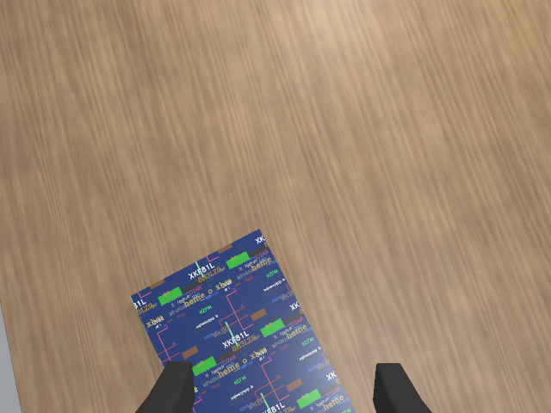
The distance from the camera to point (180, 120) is 44.6 cm.
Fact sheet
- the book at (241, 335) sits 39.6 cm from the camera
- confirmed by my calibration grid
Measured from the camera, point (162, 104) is 44.7 cm away.
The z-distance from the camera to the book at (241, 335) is 39.6 cm.
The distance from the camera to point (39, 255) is 41.4 cm.
